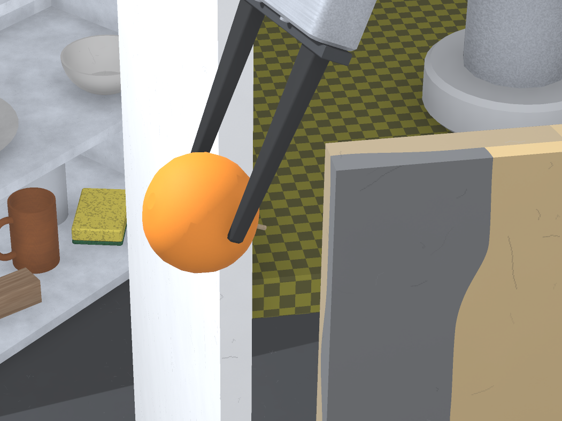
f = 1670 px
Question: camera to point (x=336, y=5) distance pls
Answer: Depth: 75.7 centimeters.

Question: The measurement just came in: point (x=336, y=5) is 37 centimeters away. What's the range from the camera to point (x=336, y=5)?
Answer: It's 37 centimeters.

